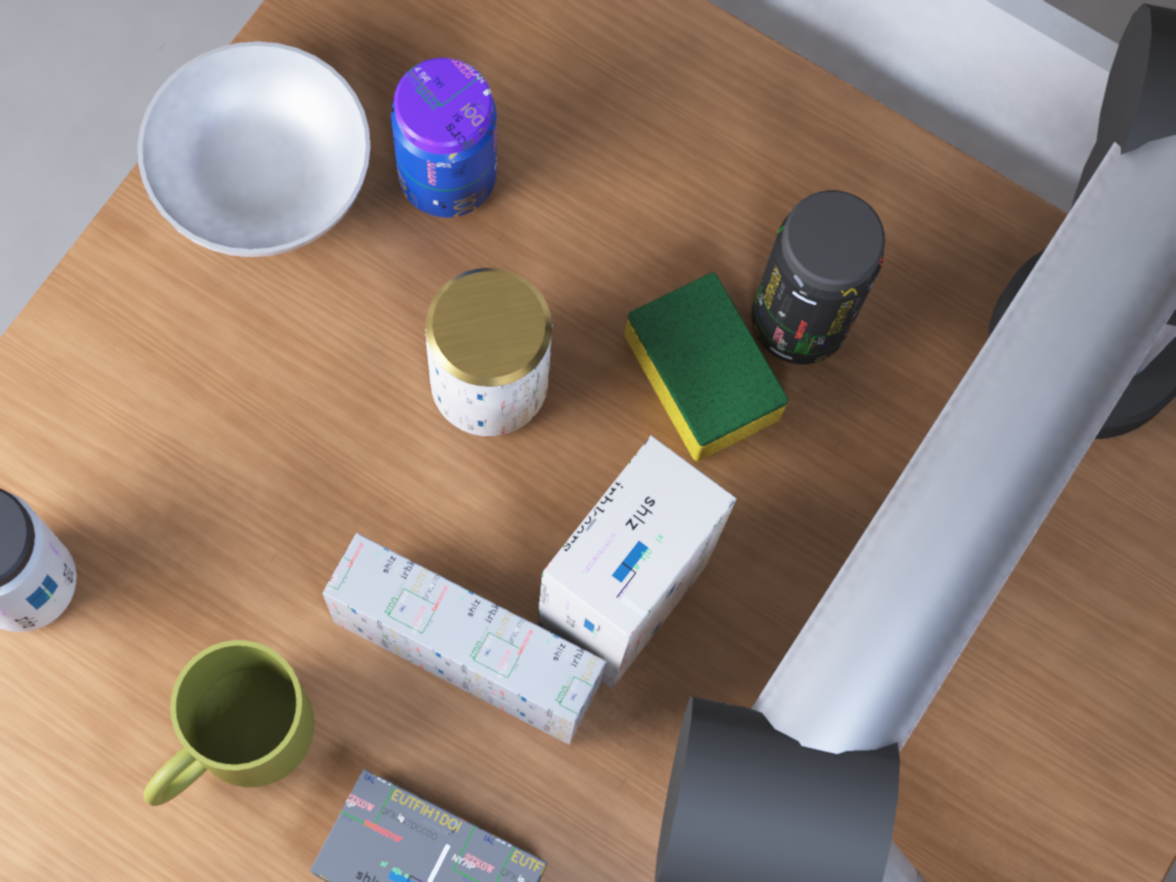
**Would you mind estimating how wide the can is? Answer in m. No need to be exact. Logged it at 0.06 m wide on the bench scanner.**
0.06

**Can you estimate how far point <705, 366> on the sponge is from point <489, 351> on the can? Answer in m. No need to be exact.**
0.13

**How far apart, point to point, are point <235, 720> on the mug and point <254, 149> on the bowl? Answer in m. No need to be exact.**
0.31

